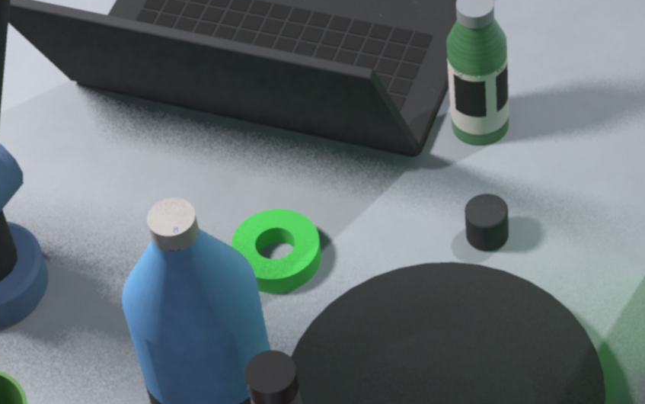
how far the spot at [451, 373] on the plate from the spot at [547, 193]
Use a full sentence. As the crow flies, the spot at [451, 373] on the plate to the spot at [547, 193] is 0.6 feet.
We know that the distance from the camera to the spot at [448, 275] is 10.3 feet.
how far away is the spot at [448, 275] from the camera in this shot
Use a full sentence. The range from the camera to the spot at [448, 275] is 10.3 feet.
